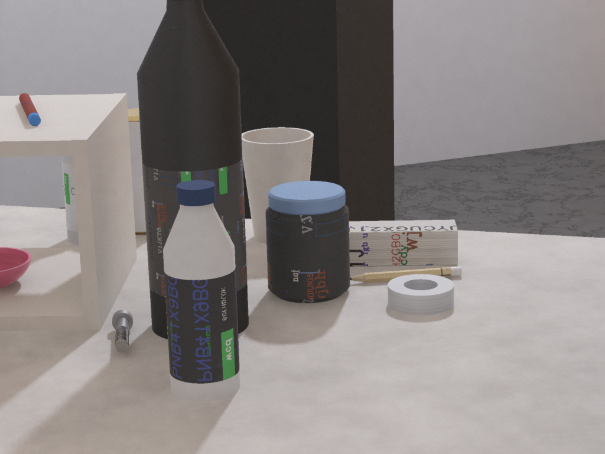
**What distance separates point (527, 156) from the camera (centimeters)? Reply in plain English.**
485 cm from the camera.

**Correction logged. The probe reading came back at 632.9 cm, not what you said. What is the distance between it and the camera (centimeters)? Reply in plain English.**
You said it's 632.9 cm.

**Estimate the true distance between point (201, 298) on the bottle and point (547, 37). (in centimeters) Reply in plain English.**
It comes to 518.4 cm.

